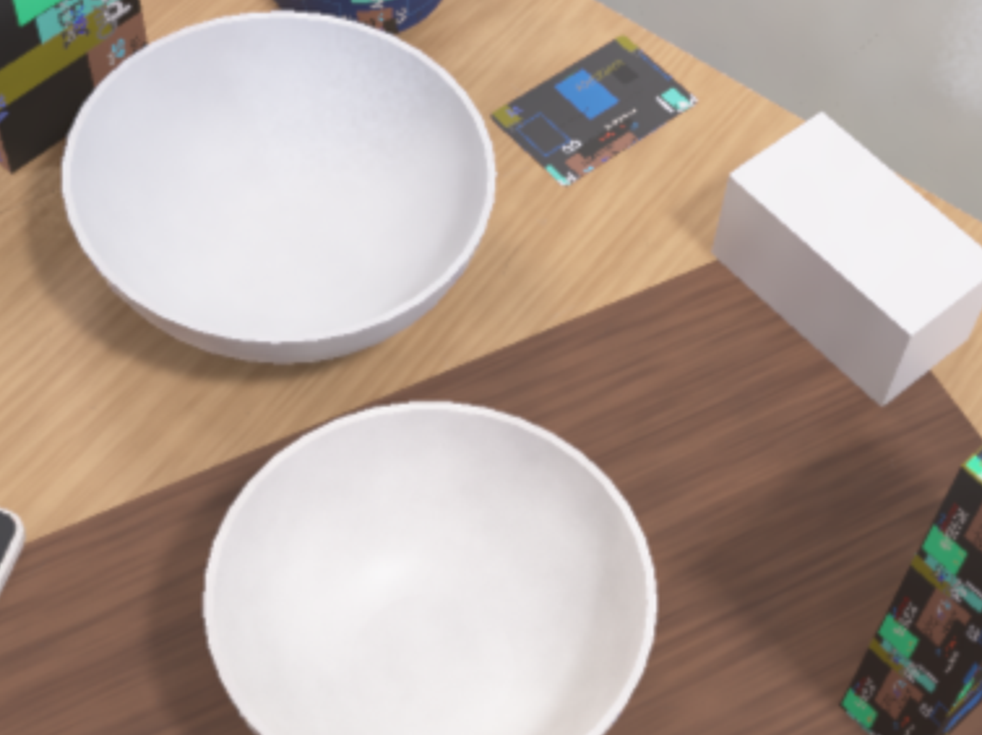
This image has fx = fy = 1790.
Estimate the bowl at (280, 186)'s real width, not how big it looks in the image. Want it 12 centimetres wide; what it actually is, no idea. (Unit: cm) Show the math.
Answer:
Depth ≈ 73.2 cm
Opposite edges: (63, 187), (493, 187)
Size in pixels = 493 − 63 = 430 px
Actual size = depth × size in pixels ÷ focal length = 73.2 × 430 ÷ 1790 = 17.6 cm
